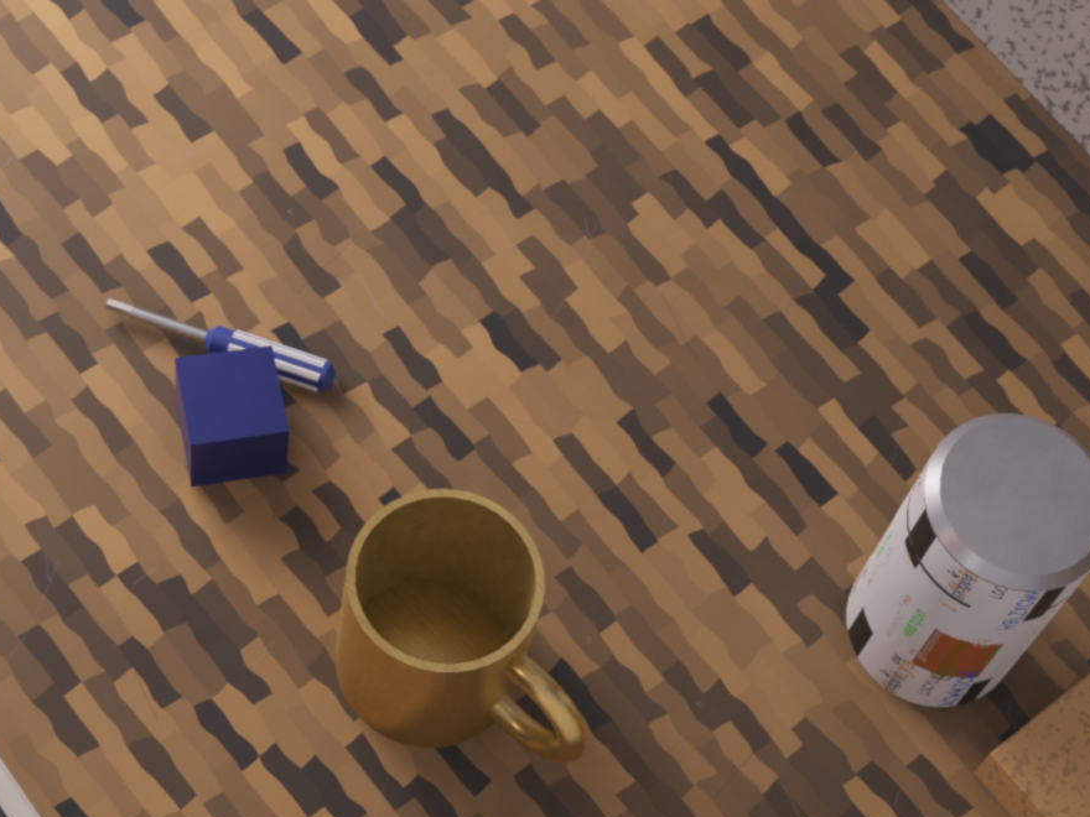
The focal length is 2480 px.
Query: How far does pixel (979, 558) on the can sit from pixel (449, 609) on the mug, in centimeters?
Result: The distance is about 20.5 centimetres.
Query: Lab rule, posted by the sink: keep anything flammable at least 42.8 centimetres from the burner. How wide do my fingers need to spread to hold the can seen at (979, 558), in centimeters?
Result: My estimate is 6.3 centimetres.
